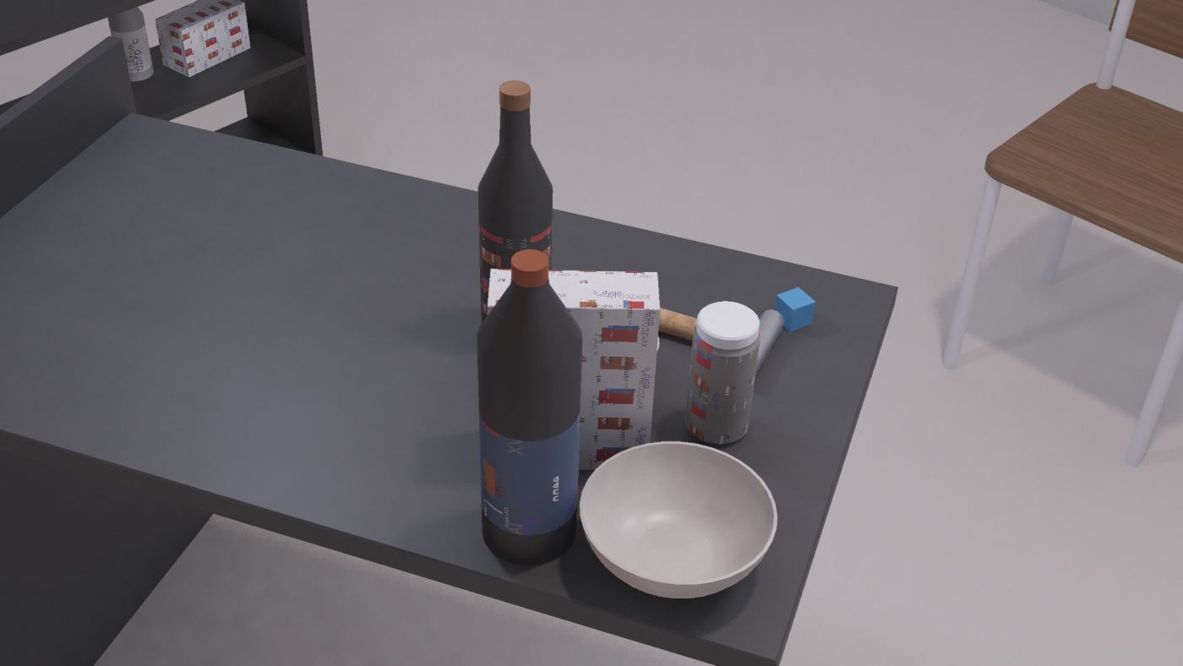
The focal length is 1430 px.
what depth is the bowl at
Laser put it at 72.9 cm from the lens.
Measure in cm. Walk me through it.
Depth ~ 72.9 cm (from the question)
Answer: 72.9 cm
